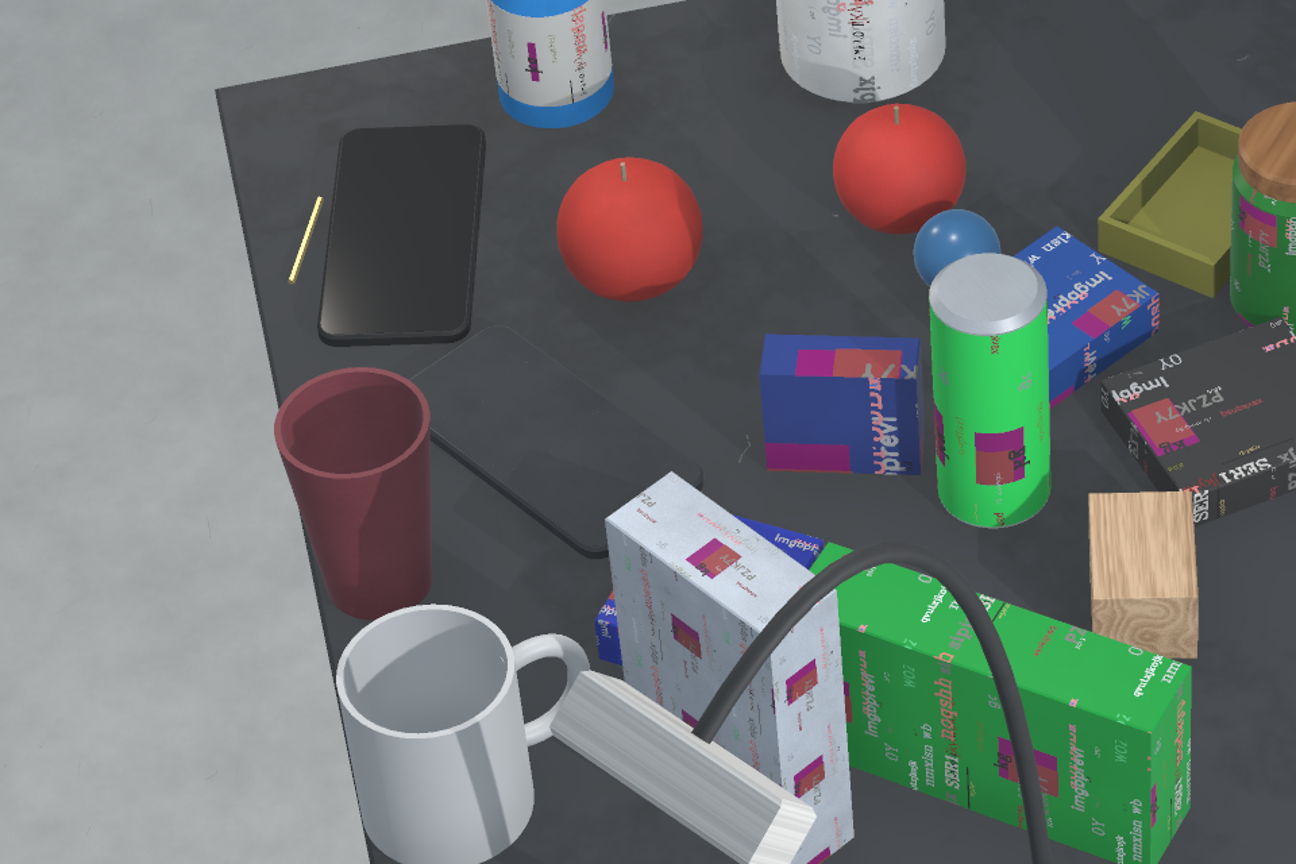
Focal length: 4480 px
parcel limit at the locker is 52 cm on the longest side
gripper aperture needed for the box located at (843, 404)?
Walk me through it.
Distance ≈ 209.4 cm
Endpoints: (762, 402), (923, 406)
Size in pixels = sqrt((923 - 762)^2 + (406 - 402)^2) = 161 px
Physical size = distance * size in pixels / focal length = 209.4 * 161 / 4480 = 7.5 cm
